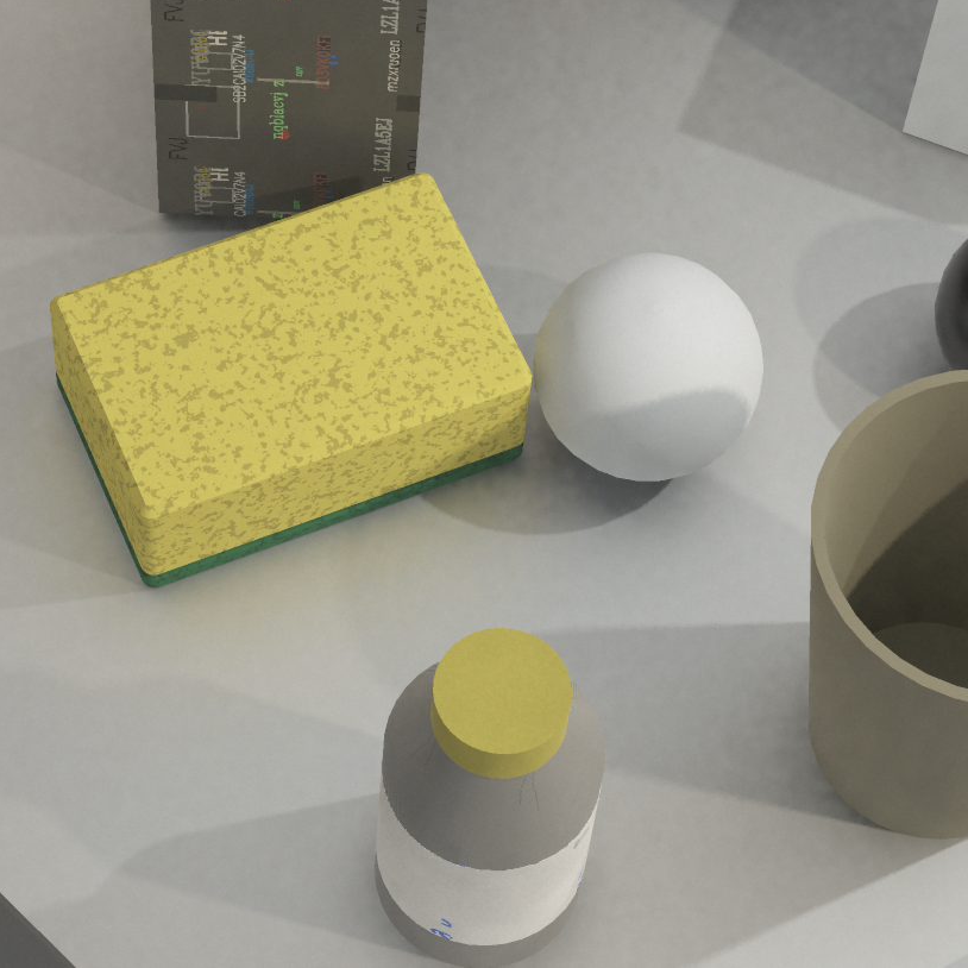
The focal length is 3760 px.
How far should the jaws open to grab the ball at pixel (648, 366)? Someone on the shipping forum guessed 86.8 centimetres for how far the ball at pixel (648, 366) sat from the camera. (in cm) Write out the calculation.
Depth ≈ 92.3 cm
Opposite edges: (565, 290), (730, 444)
Span in pixels = √((730 − 565)² + (444 − 290)²) = 226 px
True span = depth × span in pixels ÷ focal length = 92.3 × 226 ÷ 3760 = 5.5 cm
